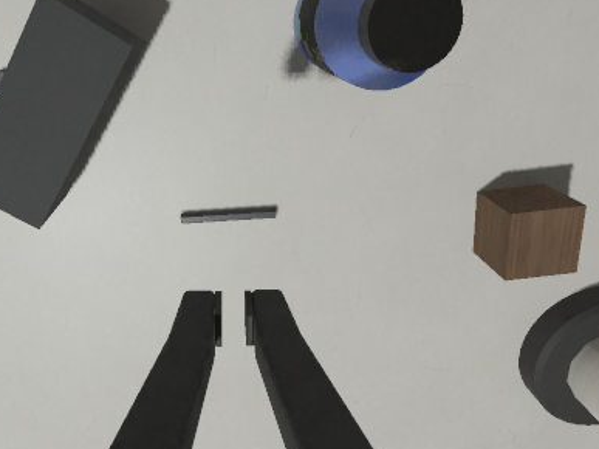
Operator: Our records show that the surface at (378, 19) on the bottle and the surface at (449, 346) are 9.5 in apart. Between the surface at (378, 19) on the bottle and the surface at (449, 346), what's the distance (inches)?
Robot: 9.5 in
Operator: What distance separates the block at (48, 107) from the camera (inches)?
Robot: 8.7 in
